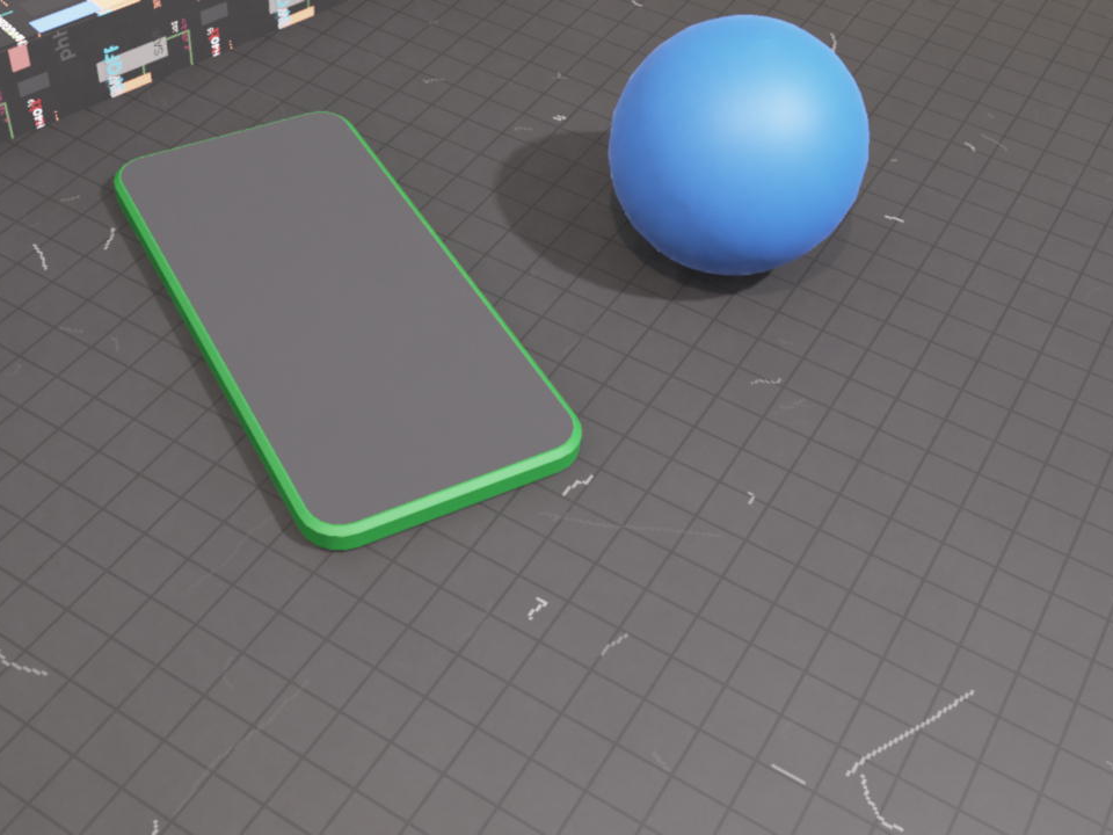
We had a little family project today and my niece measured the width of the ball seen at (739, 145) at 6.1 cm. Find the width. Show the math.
Physical size = 6.1 cm (as stated)
So the width is 6.1 cm.
